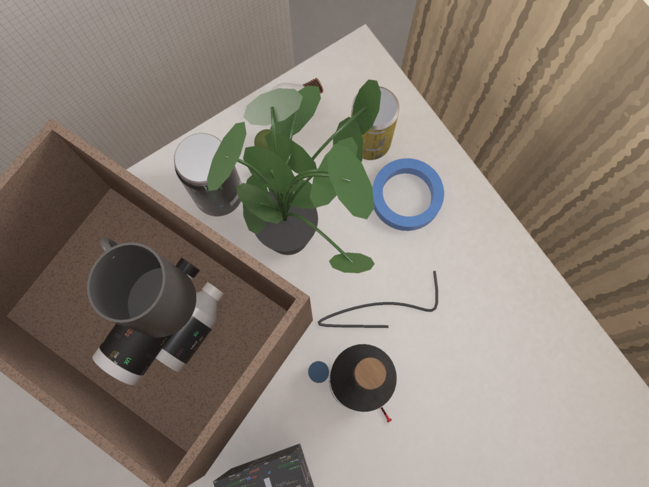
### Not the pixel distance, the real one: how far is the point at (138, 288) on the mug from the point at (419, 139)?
48.1 cm

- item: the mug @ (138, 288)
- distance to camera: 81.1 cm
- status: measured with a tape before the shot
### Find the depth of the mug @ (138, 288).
81.1 cm

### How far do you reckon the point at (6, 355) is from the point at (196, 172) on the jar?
31.1 cm

